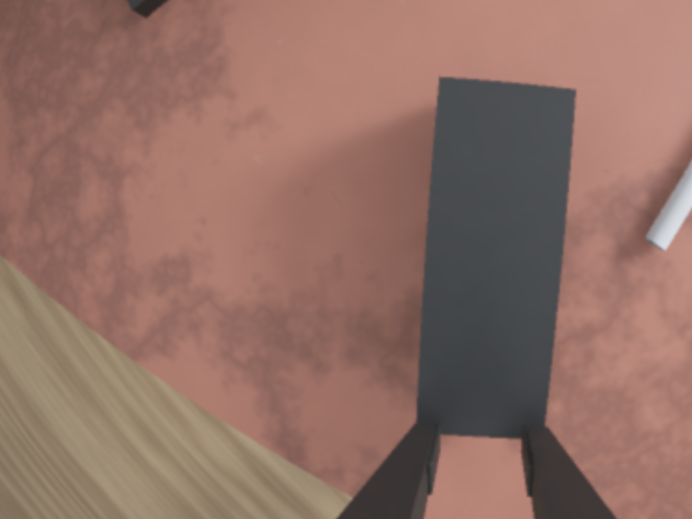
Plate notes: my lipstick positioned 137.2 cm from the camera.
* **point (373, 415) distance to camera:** 16.4 cm
